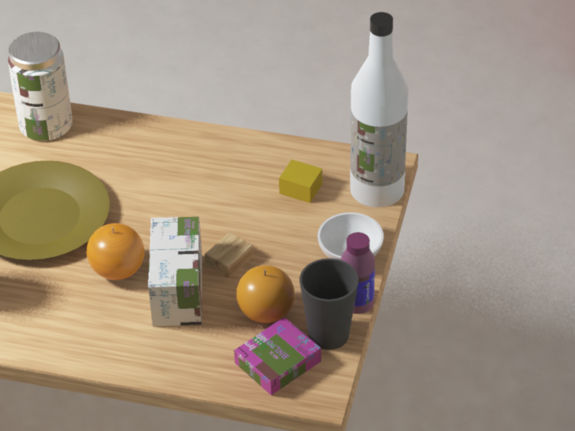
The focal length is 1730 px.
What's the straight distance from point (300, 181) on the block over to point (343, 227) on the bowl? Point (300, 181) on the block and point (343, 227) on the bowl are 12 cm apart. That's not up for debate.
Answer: 12 cm
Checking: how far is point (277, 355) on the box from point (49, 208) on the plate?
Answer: 55 cm
